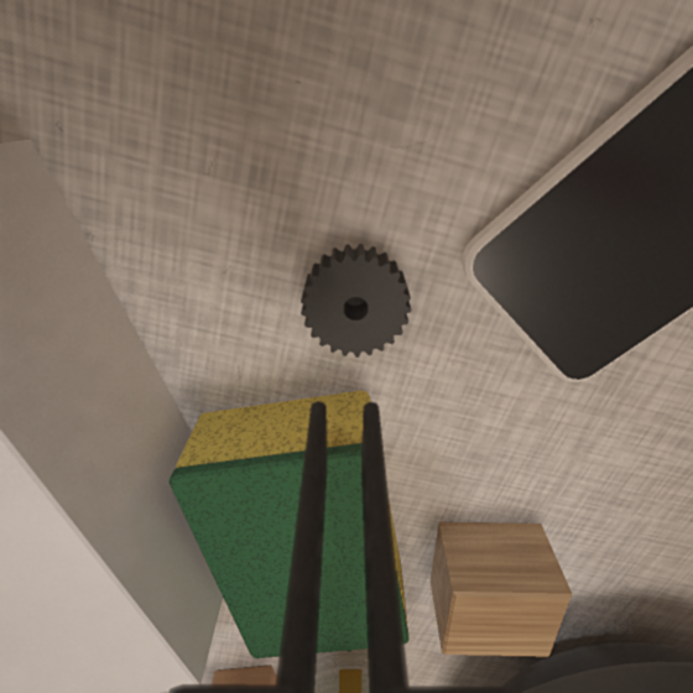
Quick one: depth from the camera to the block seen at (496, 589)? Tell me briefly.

Depth: 18.4 cm.

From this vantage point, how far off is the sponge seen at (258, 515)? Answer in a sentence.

It's roughly 16.1 cm from the lens.

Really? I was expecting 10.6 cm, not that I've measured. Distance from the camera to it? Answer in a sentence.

Its depth is about 16.1 cm.

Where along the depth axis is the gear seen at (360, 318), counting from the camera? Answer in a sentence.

It's roughly 15.5 cm from the lens.

